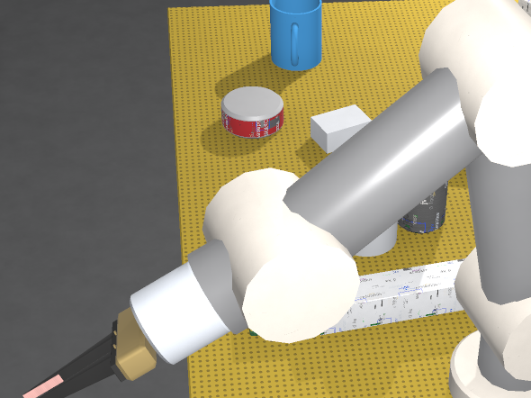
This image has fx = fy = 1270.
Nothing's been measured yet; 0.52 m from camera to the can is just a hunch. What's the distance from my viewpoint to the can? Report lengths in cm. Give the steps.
Actual size ≈ 8.2 cm
Opposite edges: (221, 112), (283, 112)
Size in the image = 283 - 221 = 62 px
Distance = focal length * actual size / size in the image = 1270 * 8.2 / 62 = 168.0 cm
